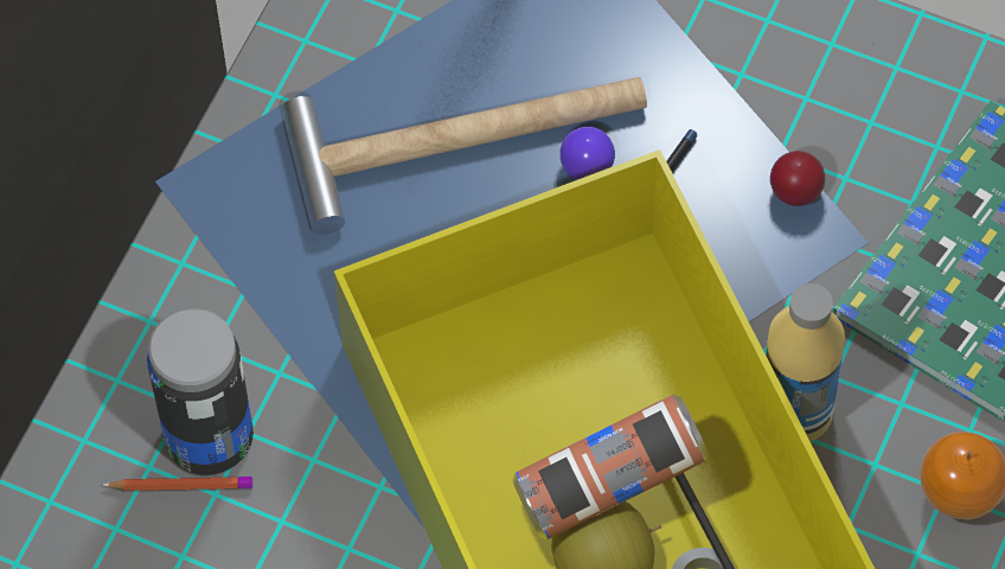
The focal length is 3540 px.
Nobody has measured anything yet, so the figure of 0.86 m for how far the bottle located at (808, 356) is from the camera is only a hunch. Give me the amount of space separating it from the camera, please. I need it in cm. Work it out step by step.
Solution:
Real size ≈ 5.4 cm
Endpoints: (766, 355), (840, 366)
Size in pixels = √((840 − 766)² + (366 − 355)²) = 75 px
Distance = focal length × real size ÷ size in pixels = 3540 × 5.4 ÷ 75 = 254.9 cm
